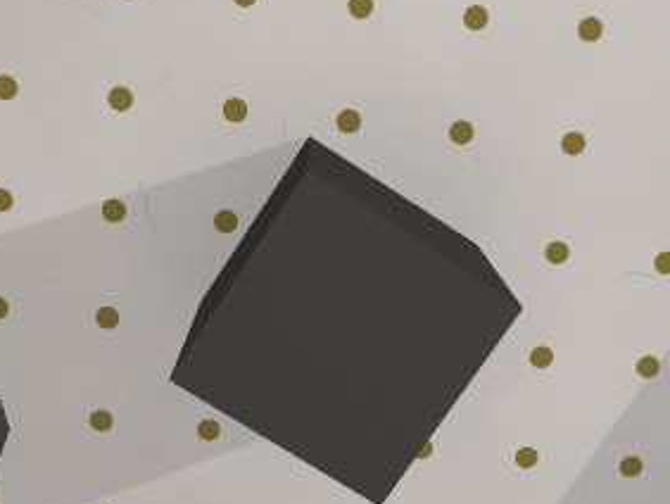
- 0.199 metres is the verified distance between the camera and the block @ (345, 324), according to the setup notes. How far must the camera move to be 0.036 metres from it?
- 0.163 metres.
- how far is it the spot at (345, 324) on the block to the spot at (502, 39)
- 0.095 metres.
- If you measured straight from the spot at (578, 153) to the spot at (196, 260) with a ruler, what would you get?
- 0.112 metres.
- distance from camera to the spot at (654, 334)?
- 0.262 metres.
